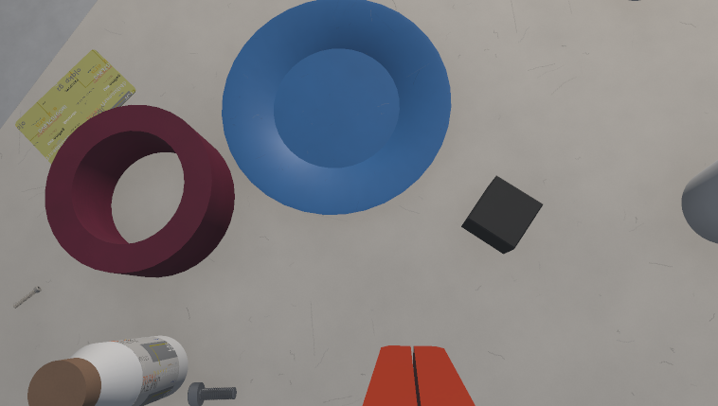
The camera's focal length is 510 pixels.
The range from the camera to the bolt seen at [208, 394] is 33.6 cm.
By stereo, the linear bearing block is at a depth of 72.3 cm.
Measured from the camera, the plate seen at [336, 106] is 37.8 cm away.
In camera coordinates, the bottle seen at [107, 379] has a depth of 26.3 cm.
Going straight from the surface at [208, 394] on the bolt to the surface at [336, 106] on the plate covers 21.9 cm.
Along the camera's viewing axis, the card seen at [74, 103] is 39.7 cm out.
